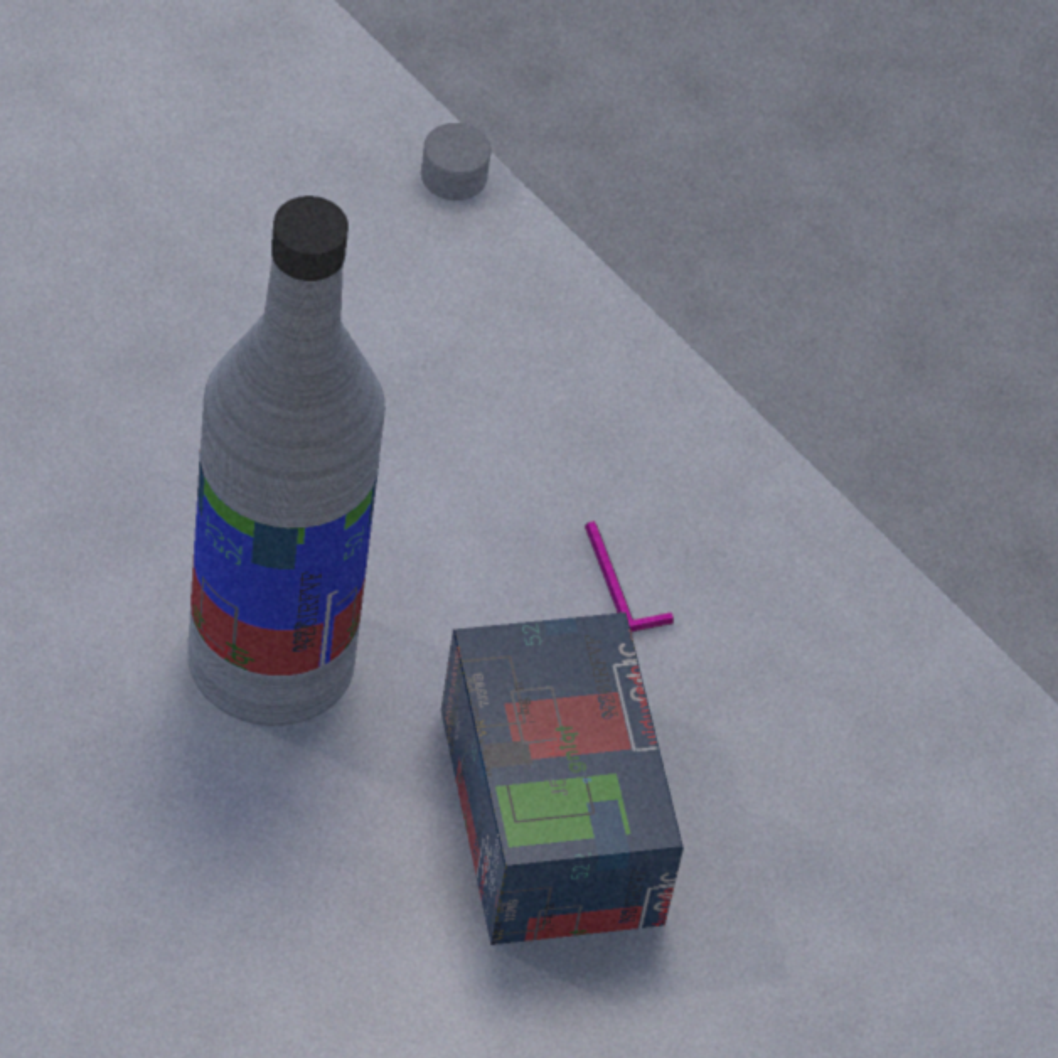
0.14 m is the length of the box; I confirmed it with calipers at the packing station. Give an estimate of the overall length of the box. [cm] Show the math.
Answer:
Physical size ≈ 14.0 cm (as stated)
No estimate is needed, so the answer is 14.0 cm.
